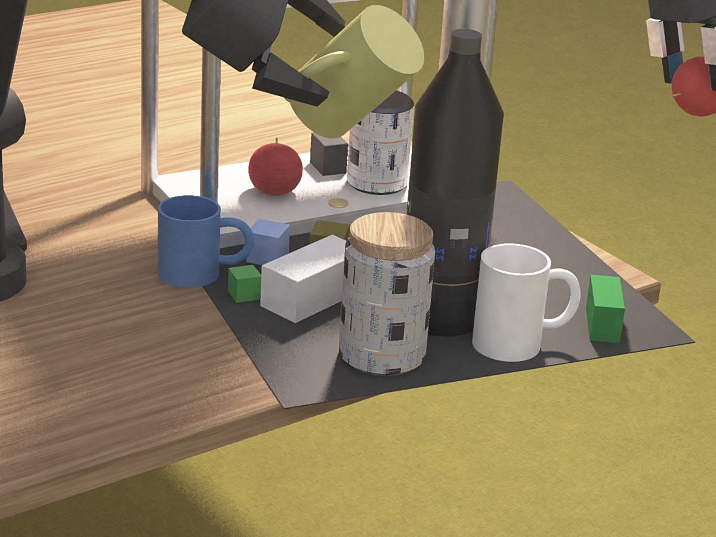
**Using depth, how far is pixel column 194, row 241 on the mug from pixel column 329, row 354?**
0.2 meters.

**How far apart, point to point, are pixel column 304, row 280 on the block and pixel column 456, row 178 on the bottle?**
0.2 meters.

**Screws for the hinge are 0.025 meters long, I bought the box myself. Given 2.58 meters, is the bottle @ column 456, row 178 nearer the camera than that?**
Yes.

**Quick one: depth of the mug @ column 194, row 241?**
1.72 meters.

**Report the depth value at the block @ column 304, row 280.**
1.67 meters.

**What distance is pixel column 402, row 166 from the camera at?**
1.94 meters.

